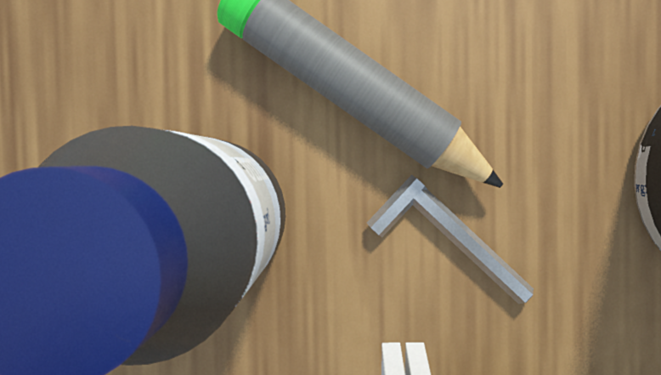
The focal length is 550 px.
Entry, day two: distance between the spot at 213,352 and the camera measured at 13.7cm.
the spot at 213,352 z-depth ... 13.7cm
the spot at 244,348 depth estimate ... 13.7cm
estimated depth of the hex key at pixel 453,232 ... 13cm
